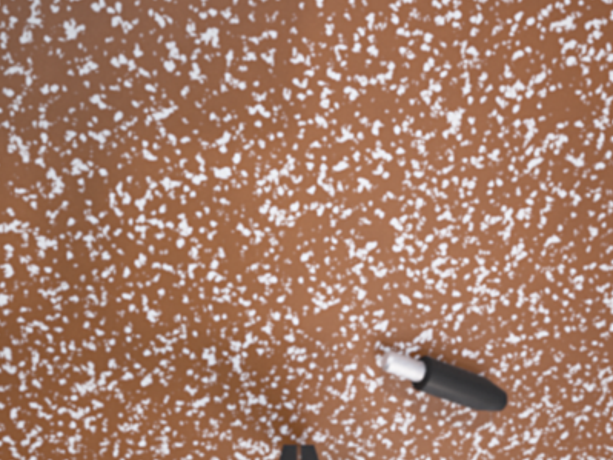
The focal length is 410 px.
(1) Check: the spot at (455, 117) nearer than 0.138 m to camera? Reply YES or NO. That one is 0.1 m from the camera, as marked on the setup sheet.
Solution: YES
